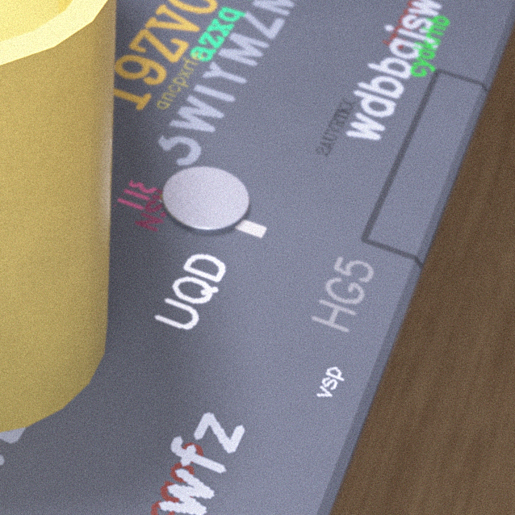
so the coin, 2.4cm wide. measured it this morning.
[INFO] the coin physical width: 2.4cm
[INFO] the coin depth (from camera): 29.6cm
